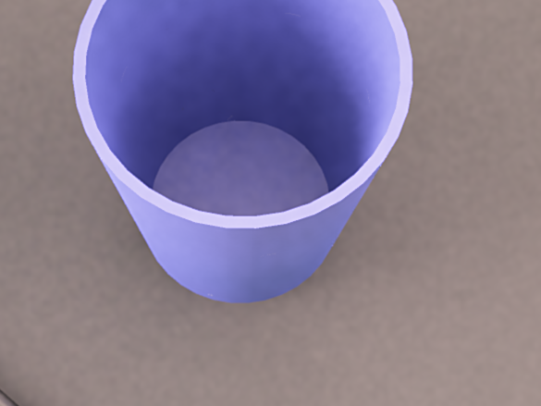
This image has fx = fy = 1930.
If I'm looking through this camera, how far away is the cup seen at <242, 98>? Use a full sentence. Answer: Measured from the camera, the cup seen at <242, 98> is 57 centimeters away.
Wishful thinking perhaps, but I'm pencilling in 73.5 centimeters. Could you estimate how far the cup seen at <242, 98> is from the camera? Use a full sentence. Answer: The depth of the cup seen at <242, 98> is 57 centimeters.
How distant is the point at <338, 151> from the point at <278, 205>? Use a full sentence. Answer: The segment joining the point at <278, 205> and the point at <338, 151> has a length of 2.9 centimeters.
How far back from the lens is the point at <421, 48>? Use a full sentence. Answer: The range from the camera to the point at <421, 48> is 59.6 centimeters.
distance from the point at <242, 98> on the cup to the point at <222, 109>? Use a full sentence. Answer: The 3D distance between the point at <242, 98> on the cup and the point at <222, 109> comes to 0.8 centimeters.
